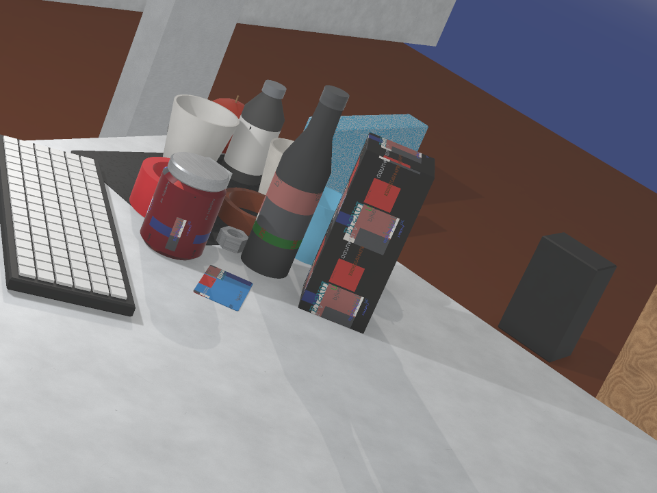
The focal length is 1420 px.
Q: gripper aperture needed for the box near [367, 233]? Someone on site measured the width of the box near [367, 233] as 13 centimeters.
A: 13 centimeters
